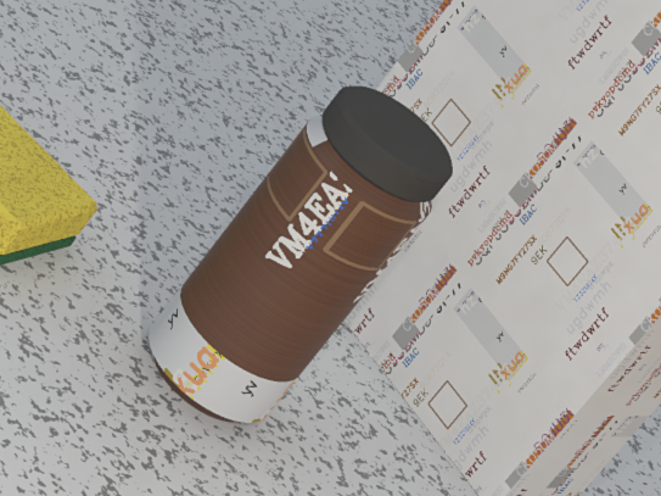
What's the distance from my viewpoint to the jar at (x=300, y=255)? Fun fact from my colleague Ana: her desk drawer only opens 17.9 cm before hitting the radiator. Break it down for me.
True size ≈ 6.0 cm
Edge pixels: (240, 209), (357, 303)
Size in pixels = sqrt((357 - 240)^2 + (303 - 209)^2) = 150 px
Focal length ≈ 2930 px
Depth = focal length * true size / size in pixels = 2930 * 6.0 / 150 = 117.2 cm
